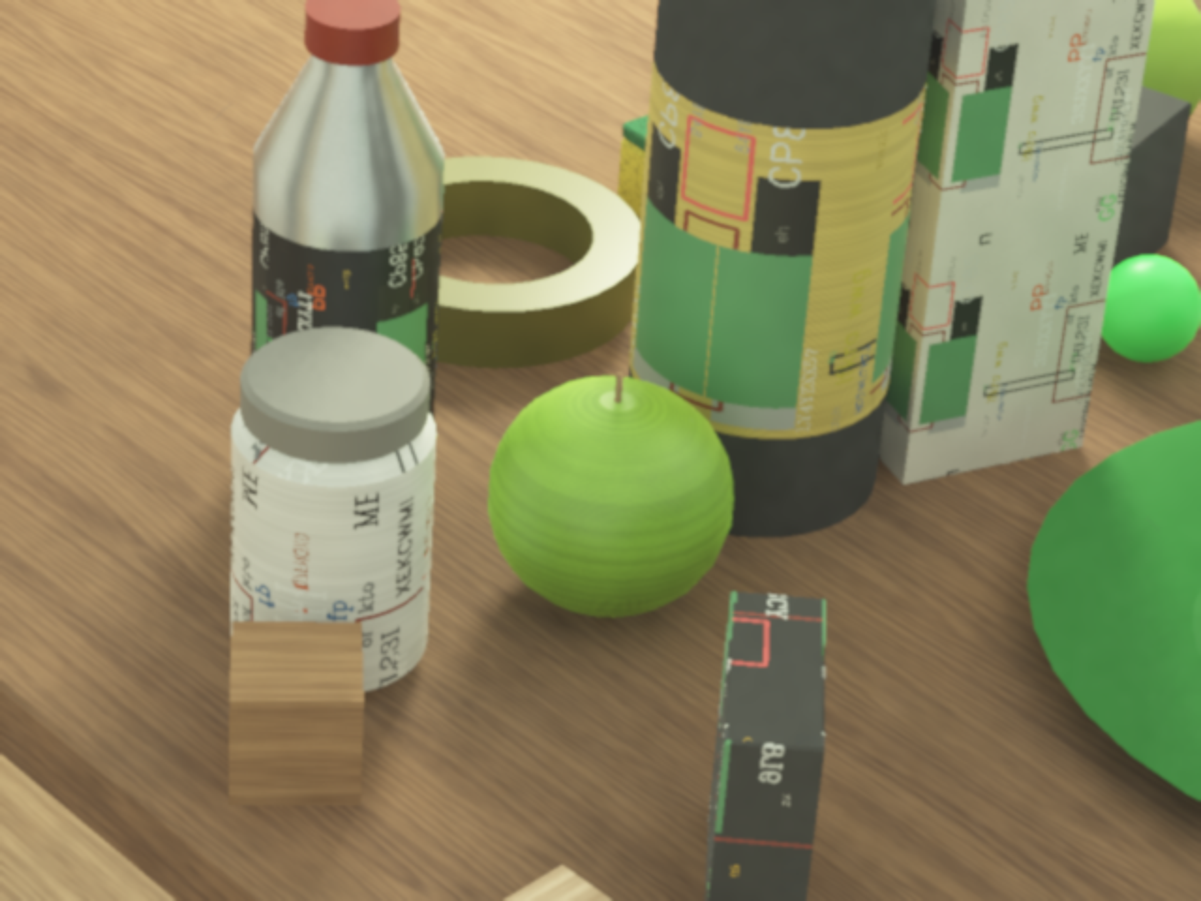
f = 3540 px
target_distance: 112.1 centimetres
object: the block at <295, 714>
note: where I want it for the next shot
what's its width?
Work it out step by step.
Distance from the camera ≈ 103.4 cm
Edge pixels: (229, 713), (363, 713)
Span in the image = 363 - 229 = 134 px
Actual span = distance from the camera · span in the image / focal length = 103.4 · 134 / 3540 = 3.9 cm
